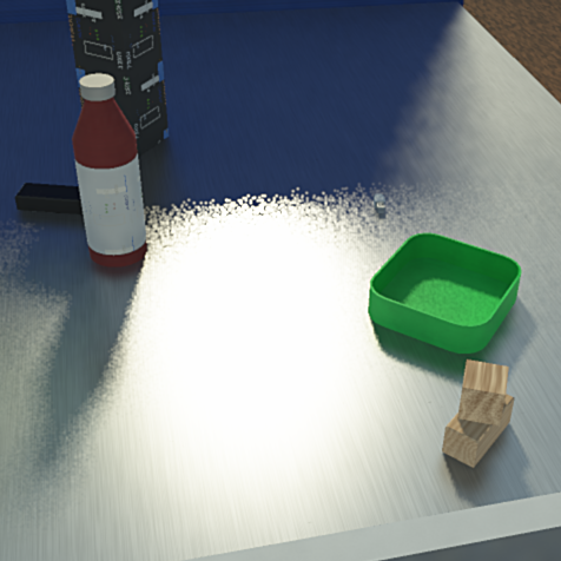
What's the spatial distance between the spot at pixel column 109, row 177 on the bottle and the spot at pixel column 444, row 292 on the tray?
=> My estimate is 33.9 cm.
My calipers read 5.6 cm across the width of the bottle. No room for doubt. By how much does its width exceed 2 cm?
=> That would be 3.6 cm.
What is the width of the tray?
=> 12.8 cm wide.
